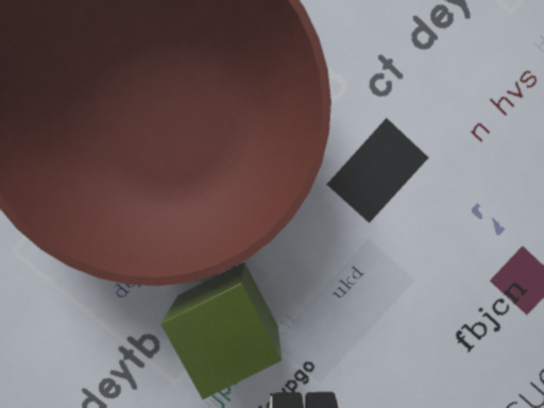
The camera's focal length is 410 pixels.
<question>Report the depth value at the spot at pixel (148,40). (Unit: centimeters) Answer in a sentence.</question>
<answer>I'd say 15.5cm.</answer>
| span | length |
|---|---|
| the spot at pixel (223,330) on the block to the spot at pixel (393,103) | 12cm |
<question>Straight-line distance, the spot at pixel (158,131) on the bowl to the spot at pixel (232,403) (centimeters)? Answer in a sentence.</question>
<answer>I get 12.9cm.</answer>
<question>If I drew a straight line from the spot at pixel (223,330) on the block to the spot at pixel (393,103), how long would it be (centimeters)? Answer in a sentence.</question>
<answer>I get 12cm.</answer>
